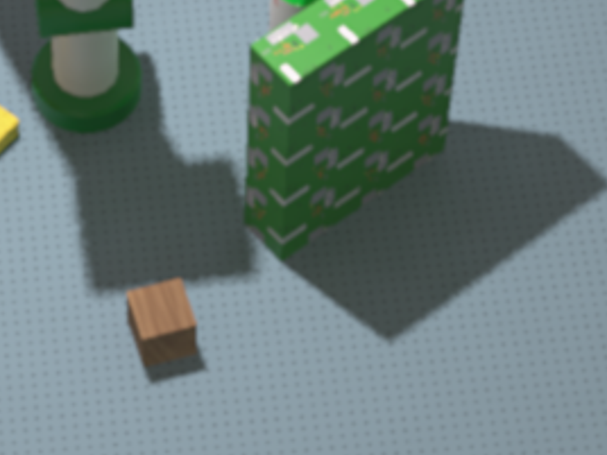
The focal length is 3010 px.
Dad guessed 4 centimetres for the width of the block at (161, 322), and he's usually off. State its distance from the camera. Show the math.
Actual span: about 5.8 cm
Opposite edges: (132, 330), (193, 314)
Span in pixels = sqrt((193 - 132)^2 + (330 - 314)^2) = 63 px
Distance from the camera = focal length * actual span / span in pixels = 3010 * 5.8 / 63 = 277.1 cm
